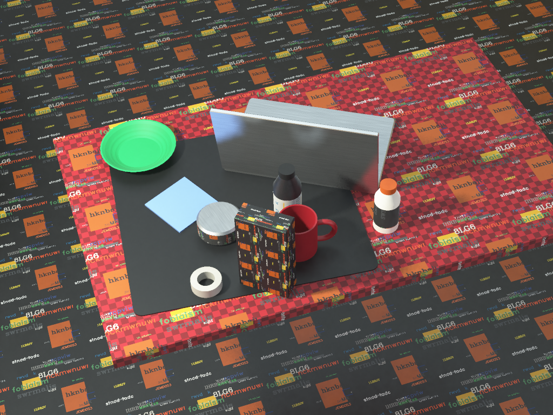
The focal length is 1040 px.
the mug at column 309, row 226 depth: 191 centimeters
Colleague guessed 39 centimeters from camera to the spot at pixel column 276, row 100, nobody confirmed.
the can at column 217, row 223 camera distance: 191 centimeters
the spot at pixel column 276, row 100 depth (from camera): 219 centimeters
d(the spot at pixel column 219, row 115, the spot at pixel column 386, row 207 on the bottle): 35 centimeters
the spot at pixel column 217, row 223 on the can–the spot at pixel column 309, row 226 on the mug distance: 17 centimeters
